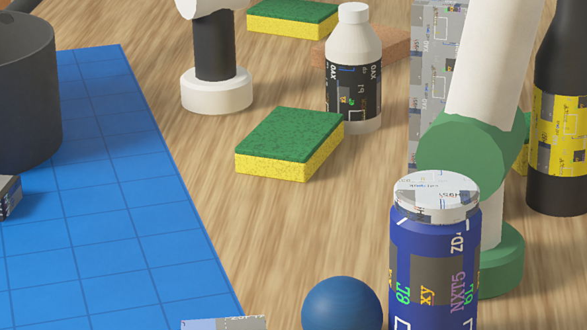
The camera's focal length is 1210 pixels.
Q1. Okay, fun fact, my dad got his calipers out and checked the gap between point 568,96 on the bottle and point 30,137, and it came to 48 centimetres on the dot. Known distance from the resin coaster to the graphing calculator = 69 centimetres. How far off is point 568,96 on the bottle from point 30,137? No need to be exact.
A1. 48 centimetres

